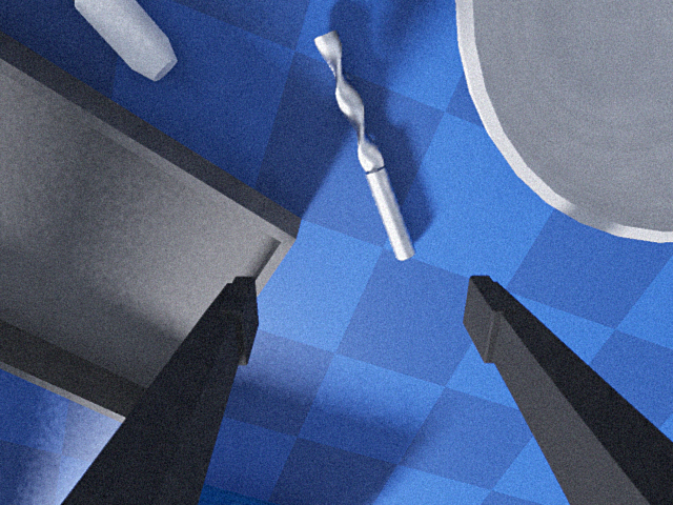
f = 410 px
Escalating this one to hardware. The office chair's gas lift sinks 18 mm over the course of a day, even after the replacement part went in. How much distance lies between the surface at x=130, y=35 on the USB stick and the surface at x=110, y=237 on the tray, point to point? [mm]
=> 69 mm
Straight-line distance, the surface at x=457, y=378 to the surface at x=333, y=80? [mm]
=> 131 mm
